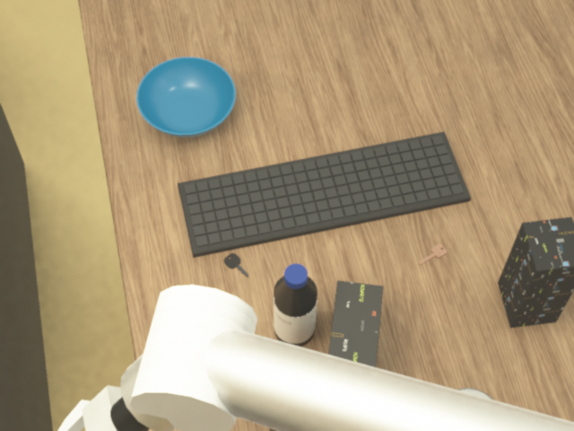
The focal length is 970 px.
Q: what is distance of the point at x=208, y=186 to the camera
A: 150 centimetres
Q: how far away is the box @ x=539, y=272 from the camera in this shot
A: 125 centimetres
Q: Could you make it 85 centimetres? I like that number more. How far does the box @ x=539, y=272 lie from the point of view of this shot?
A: 125 centimetres
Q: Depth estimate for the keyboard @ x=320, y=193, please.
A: 149 centimetres
